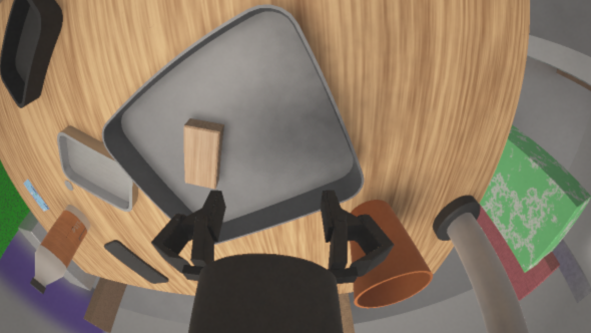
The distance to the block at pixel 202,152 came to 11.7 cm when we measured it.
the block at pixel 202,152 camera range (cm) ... 11.7
